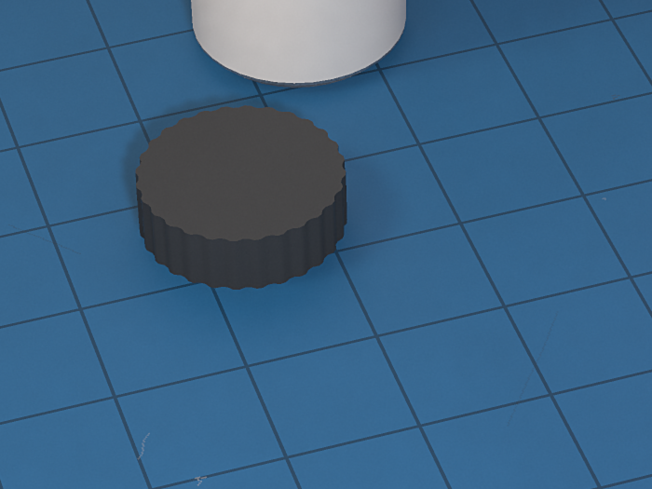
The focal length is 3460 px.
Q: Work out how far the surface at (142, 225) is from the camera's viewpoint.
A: roughly 99.8 cm
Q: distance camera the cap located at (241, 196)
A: roughly 98.5 cm
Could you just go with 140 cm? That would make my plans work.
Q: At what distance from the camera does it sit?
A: roughly 98.5 cm
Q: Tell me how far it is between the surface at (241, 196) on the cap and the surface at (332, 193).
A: roughly 2.6 cm
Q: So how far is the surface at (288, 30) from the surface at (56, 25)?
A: roughly 8.6 cm
